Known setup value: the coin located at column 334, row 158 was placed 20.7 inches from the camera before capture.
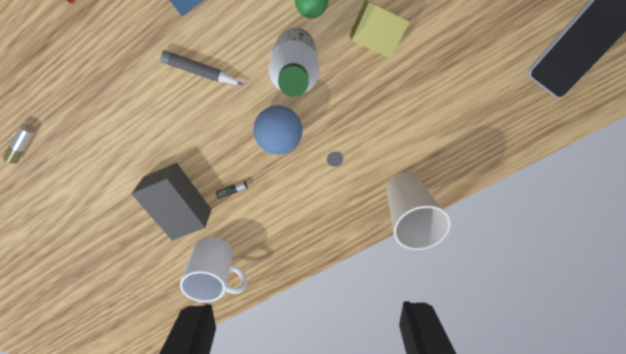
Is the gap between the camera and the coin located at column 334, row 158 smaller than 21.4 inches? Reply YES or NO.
YES

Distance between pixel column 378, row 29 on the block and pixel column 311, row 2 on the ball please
about 3.2 inches

